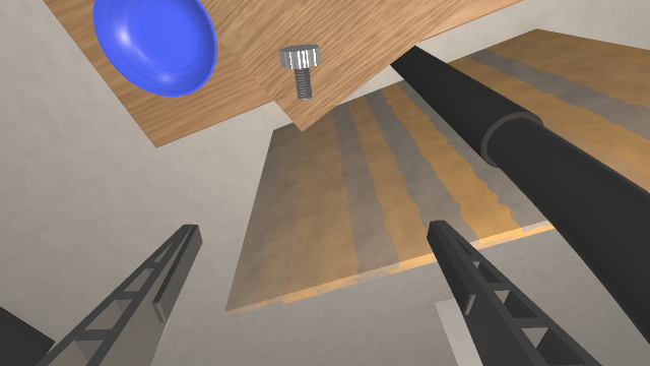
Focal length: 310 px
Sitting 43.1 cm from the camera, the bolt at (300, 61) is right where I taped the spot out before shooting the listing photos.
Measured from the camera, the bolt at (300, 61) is 43.1 cm away.
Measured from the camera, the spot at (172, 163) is 146.3 cm away.
